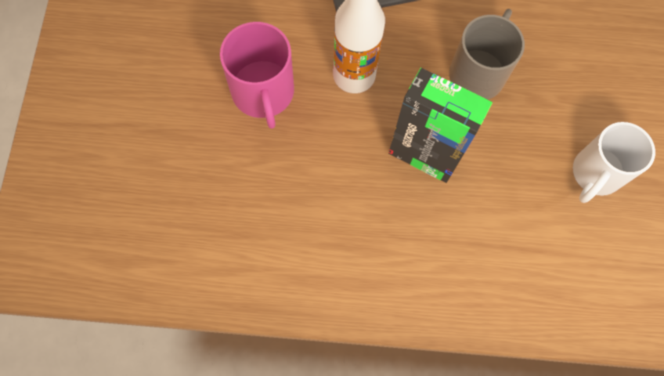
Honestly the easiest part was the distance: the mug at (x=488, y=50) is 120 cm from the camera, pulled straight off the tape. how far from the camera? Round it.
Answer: 120 cm
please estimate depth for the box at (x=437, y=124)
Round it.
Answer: ~95 cm
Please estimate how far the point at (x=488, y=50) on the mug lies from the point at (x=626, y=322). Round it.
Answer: ~54 cm
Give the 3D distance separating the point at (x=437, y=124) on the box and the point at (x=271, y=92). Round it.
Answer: ~30 cm
